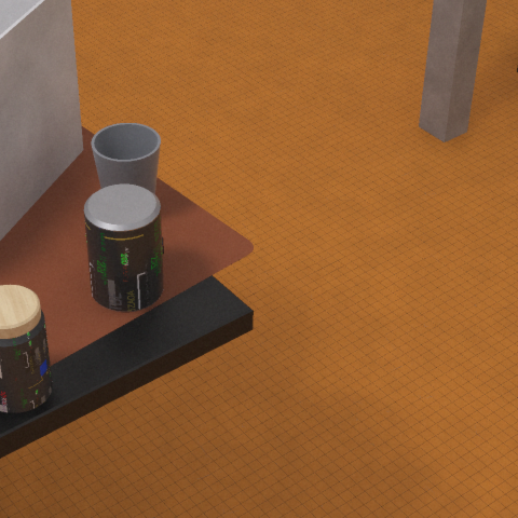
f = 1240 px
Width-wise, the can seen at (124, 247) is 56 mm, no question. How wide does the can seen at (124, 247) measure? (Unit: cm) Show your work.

True size ≈ 5.6 cm (from the question)
There's nothing to calculate: the width is 5.6 cm.
